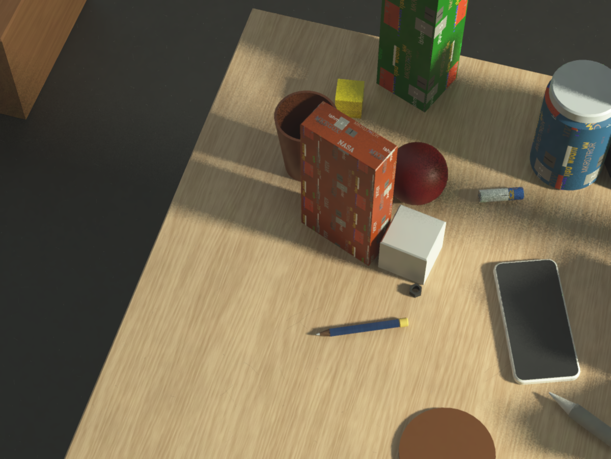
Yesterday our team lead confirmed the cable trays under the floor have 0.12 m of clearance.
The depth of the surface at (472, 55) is 2.8 m.
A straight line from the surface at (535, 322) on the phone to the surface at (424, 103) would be 0.3 m long.
